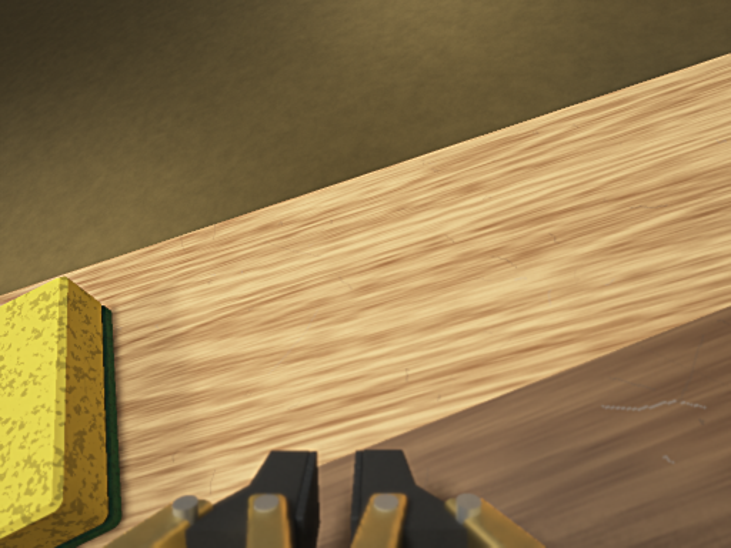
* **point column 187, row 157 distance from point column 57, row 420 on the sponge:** 189.2 cm
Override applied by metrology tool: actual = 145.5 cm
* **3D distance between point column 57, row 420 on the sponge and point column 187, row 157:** 145.5 cm
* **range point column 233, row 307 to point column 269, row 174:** 120.7 cm
